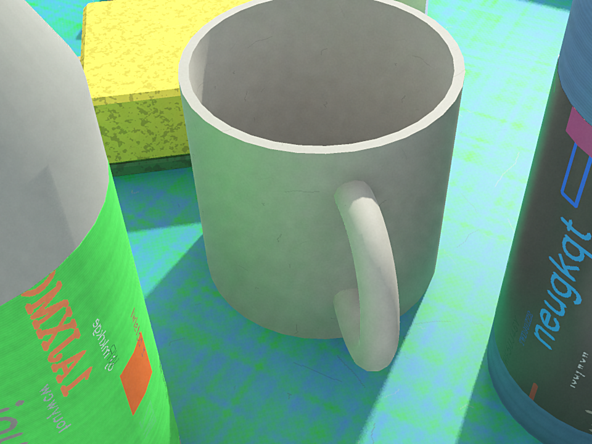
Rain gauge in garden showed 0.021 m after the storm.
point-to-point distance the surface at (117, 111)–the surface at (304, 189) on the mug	0.111 m
